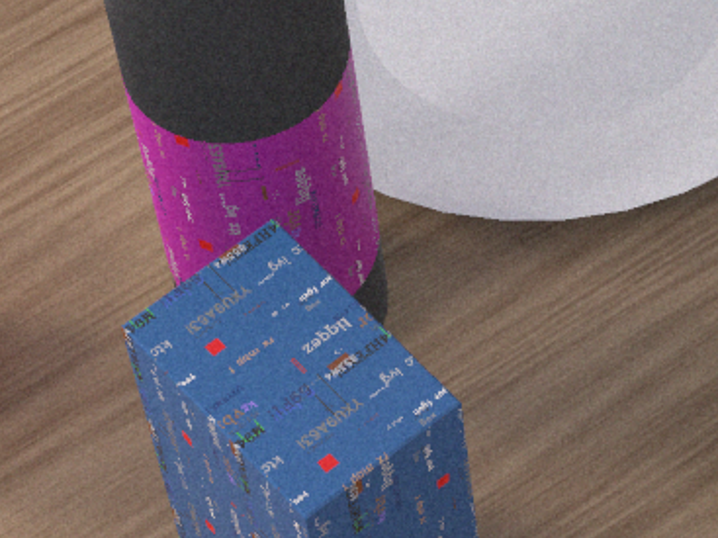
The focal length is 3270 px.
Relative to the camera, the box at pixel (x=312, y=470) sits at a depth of 38 in.
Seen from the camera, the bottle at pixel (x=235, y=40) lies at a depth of 40 in.
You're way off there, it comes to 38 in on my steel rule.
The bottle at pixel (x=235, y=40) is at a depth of 38 in.
